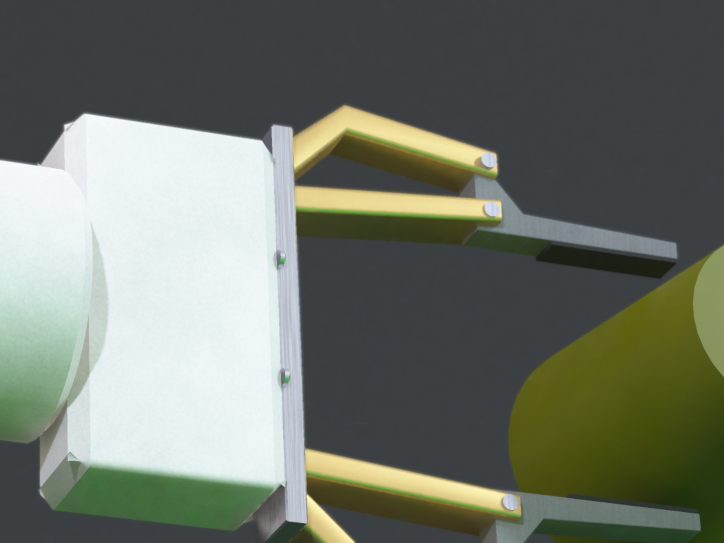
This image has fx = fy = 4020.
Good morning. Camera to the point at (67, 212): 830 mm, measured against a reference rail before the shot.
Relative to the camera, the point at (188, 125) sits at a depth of 1512 mm.
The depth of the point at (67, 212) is 830 mm.
